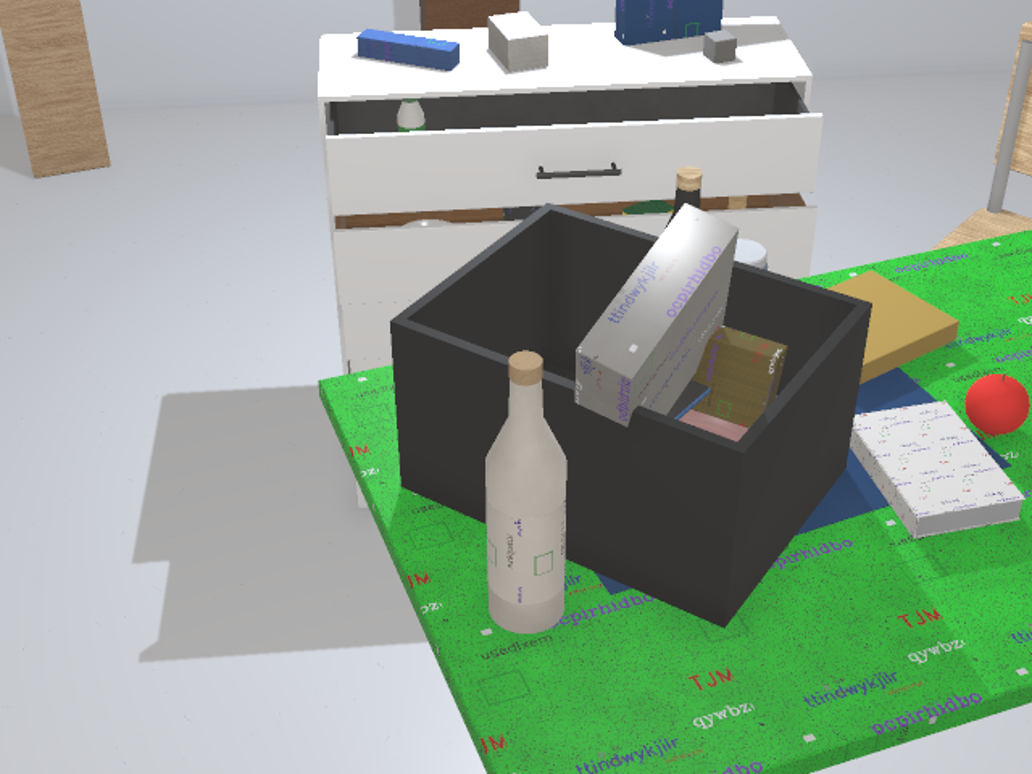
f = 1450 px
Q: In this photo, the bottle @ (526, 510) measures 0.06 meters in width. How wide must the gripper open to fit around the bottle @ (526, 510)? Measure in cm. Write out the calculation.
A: True size: about 6.0 cm (as stated)
No estimate is needed, so the answer is 6.0 cm.
